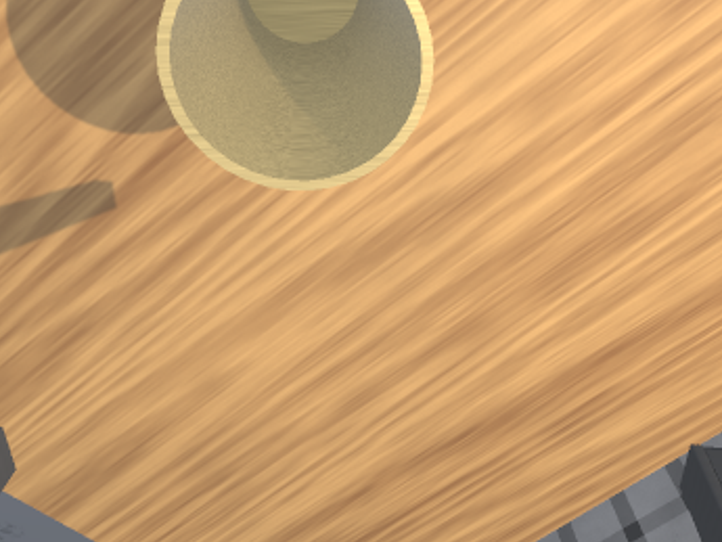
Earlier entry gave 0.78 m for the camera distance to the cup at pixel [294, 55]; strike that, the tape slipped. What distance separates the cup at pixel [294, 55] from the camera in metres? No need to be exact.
0.26
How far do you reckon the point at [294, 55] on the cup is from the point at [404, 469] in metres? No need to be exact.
0.25
